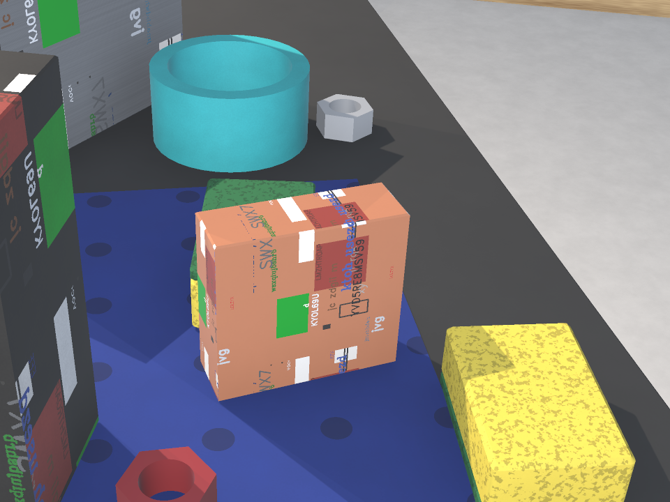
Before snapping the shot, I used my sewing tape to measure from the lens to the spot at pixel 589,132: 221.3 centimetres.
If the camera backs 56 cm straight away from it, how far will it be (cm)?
277.3 cm

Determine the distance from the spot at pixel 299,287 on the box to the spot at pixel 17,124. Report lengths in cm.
~13.7 cm

